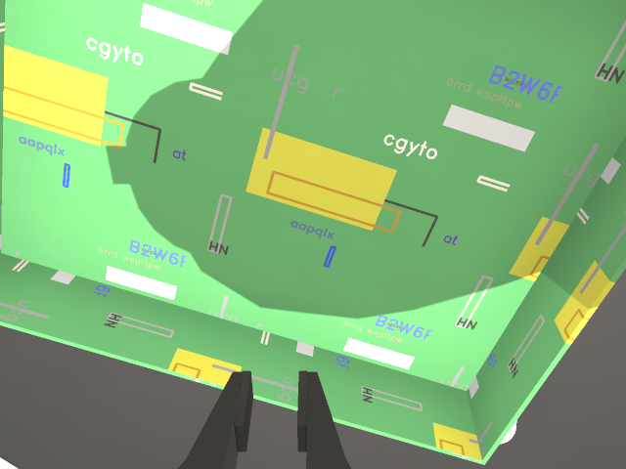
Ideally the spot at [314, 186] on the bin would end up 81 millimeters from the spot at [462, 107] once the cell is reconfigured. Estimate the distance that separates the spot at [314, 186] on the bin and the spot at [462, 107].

84 millimeters

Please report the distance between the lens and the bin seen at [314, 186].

289 millimeters

